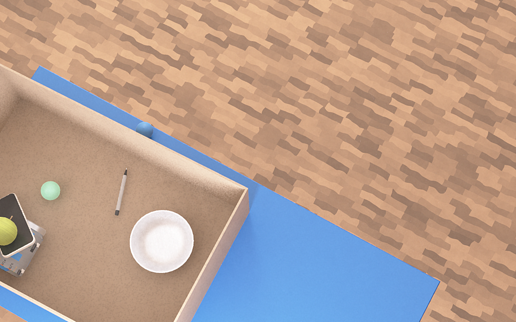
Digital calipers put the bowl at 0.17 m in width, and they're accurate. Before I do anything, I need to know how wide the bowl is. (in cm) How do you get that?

Real size ≈ 17.0 cm (from the question)
No estimate is needed, so the answer is 17.0 cm.
